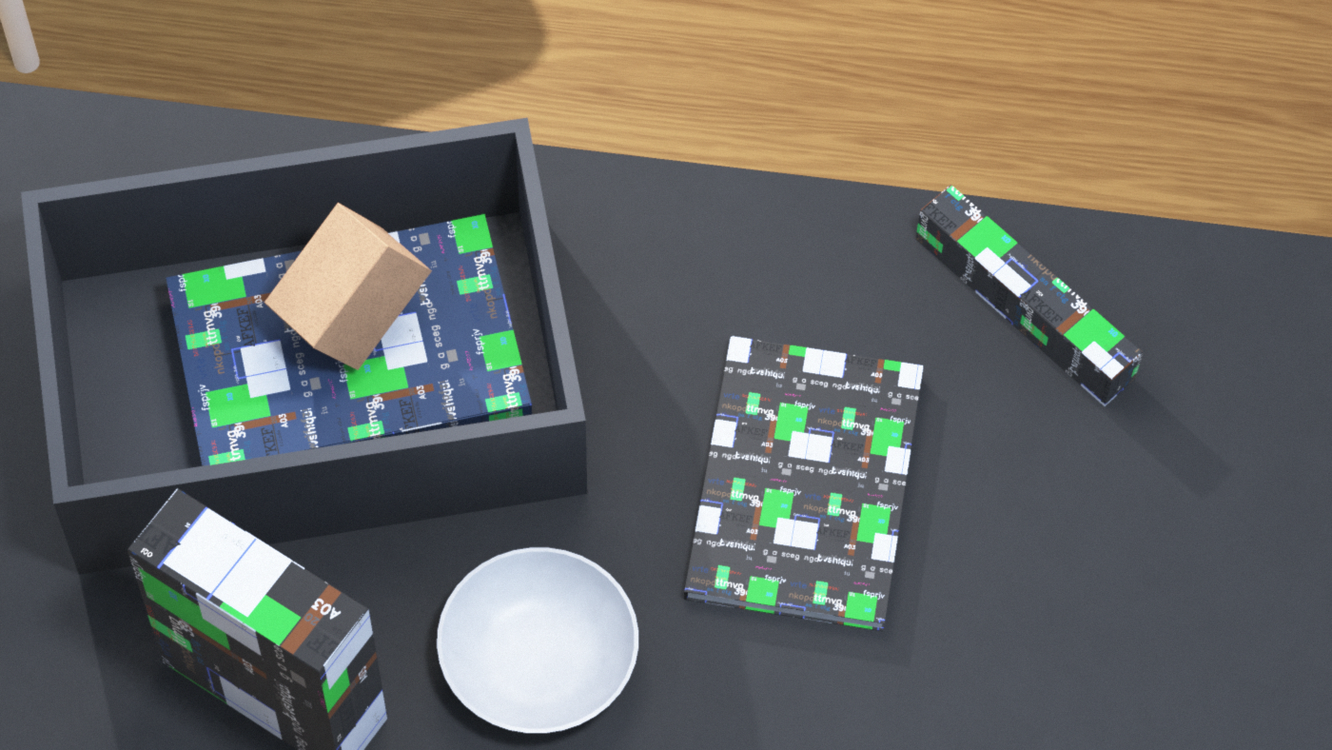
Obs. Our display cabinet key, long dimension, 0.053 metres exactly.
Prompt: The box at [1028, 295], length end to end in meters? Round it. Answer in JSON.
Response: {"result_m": 0.2}

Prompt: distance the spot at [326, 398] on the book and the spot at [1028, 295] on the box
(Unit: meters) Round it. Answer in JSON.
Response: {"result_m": 0.5}

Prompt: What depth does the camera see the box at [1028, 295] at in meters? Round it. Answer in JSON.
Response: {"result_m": 2.5}

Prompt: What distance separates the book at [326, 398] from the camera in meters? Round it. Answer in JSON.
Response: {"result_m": 2.4}

